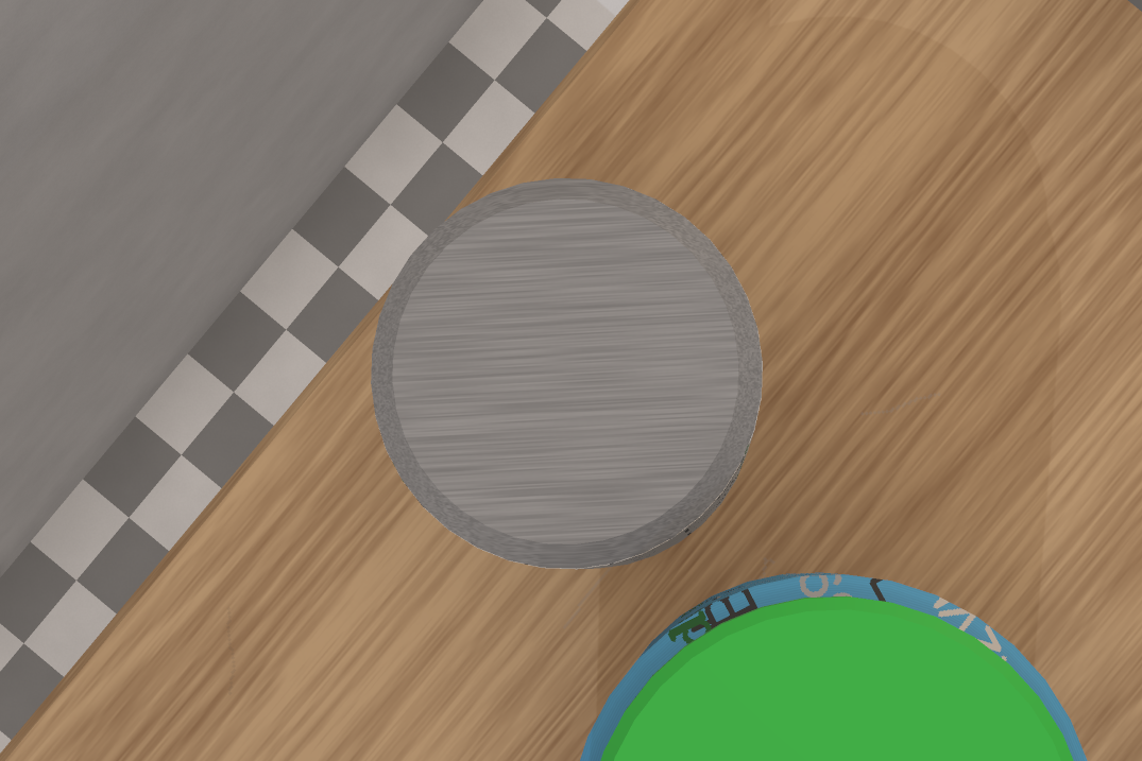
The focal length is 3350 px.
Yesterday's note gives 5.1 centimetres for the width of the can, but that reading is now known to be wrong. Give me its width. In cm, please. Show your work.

Depth ≈ 56.2 cm
Edges: (371, 373), (762, 373)
Size in the image = 762 − 371 = 391 px
True size = depth × size in the image / focal length = 56.2 × 391 / 3350 = 6.6 cm
